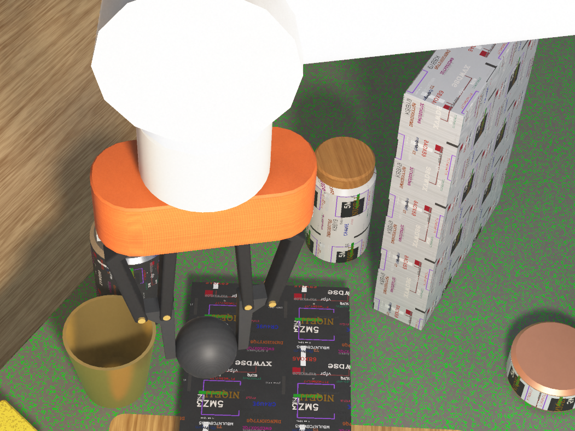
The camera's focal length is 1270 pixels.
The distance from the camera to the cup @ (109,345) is 119.9 centimetres.
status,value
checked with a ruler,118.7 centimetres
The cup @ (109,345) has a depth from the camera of 118.7 centimetres.
